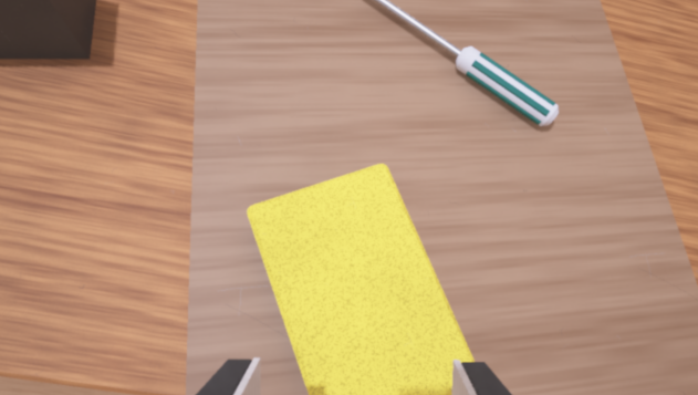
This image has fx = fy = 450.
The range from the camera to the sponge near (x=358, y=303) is 0.198m.
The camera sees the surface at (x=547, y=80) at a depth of 0.287m.
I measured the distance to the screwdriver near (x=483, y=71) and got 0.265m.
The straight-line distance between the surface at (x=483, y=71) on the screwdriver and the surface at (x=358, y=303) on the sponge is 0.159m.
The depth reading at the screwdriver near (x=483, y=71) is 0.265m.
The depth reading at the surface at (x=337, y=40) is 0.279m.
